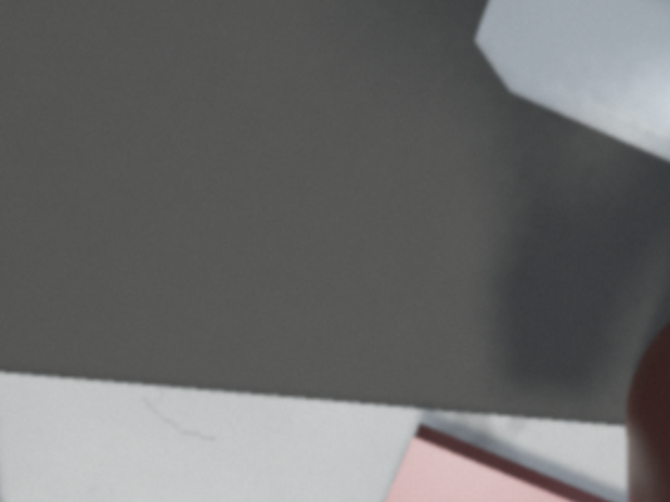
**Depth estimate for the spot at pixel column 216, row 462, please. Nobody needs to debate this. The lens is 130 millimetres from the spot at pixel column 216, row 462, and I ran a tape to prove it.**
130 millimetres from the camera.

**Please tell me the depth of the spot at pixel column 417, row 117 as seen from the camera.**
That's 104 millimetres.

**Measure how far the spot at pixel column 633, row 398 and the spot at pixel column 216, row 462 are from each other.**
I get 62 millimetres.

